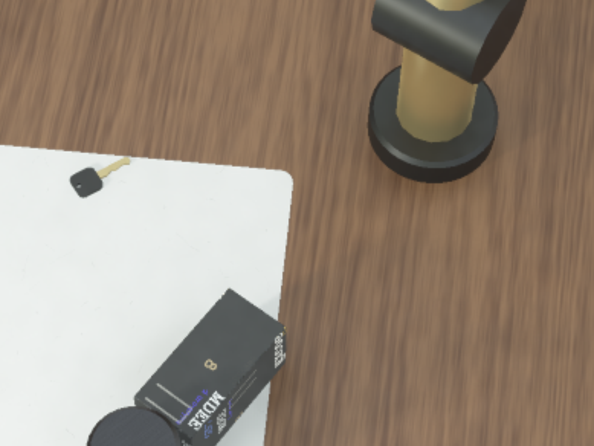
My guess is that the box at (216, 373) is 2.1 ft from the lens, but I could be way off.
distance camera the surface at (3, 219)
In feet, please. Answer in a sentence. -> Relative to the camera, the surface at (3, 219) sits at a depth of 5.3 ft.
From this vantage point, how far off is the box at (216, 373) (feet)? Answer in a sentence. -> The box at (216, 373) sits 4.8 ft from the camera.
